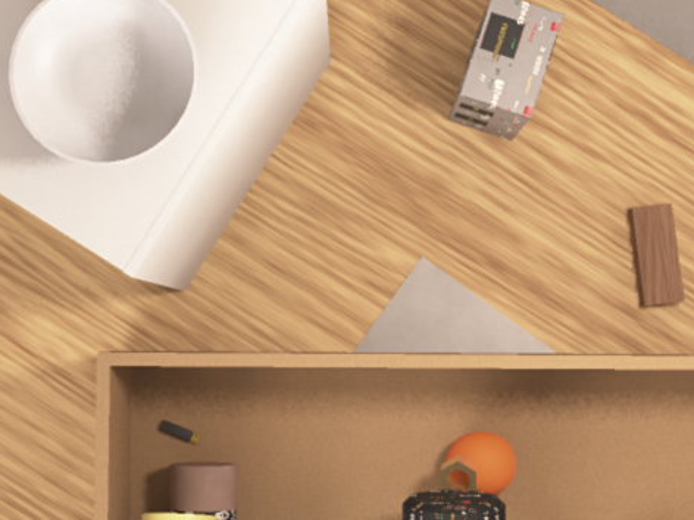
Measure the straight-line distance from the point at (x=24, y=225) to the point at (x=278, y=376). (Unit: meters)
0.28
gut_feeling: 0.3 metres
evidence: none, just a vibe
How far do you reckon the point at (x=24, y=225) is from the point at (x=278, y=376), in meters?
0.28
